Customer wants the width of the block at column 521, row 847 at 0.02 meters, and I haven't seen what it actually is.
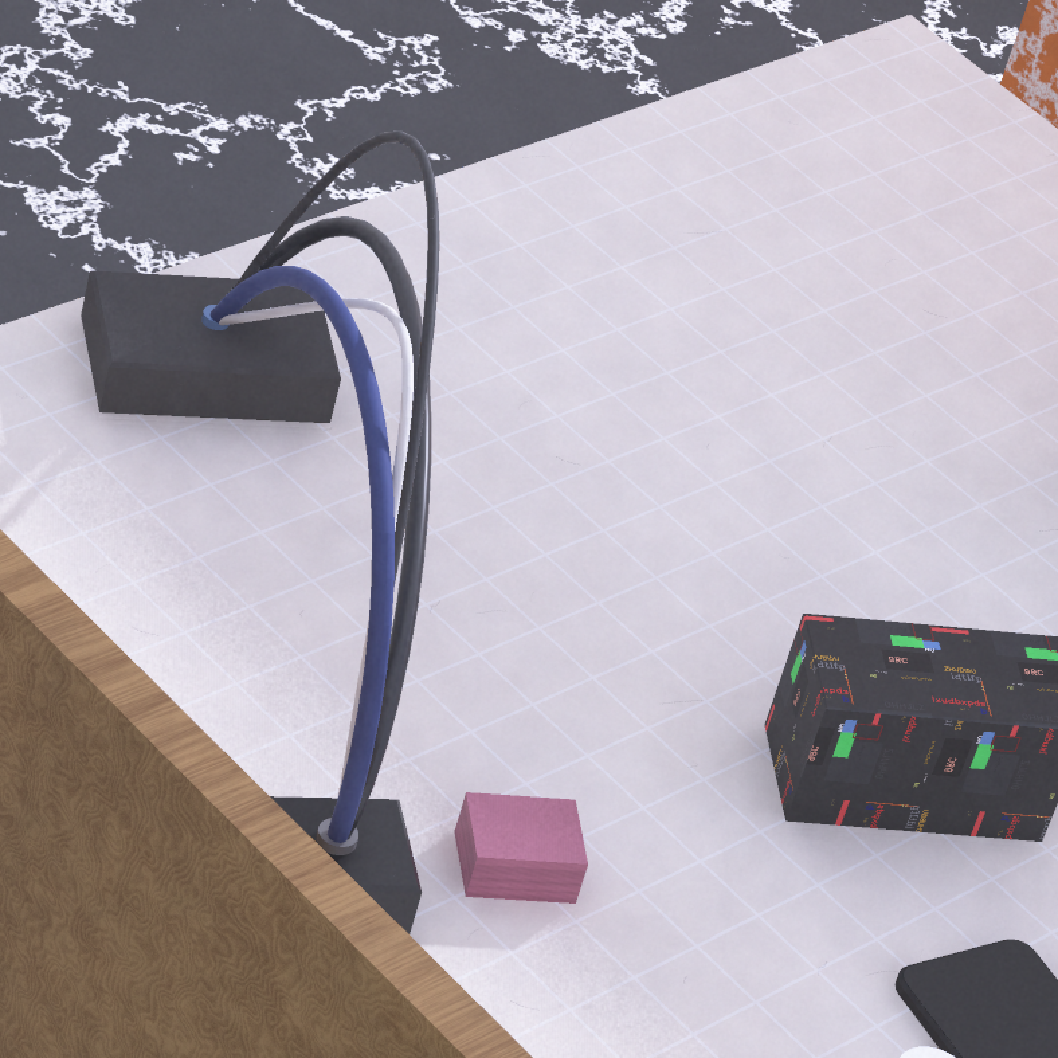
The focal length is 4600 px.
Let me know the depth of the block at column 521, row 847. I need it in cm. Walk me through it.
Actual size ≈ 5.6 cm
Endpoints: (457, 844), (585, 851)
Apparent size = √((585 - 457)² + (851 - 844)²) = 128 px
Depth = focal length × actual size / apparent size = 4600 × 5.6 / 128 = 201.2 cm
